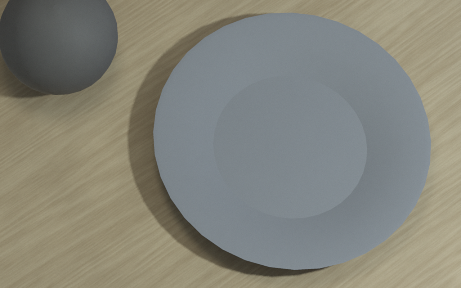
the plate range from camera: 87 centimetres
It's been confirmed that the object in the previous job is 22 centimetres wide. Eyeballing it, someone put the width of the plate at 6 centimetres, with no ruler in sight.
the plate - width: 16 centimetres
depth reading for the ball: 82 centimetres
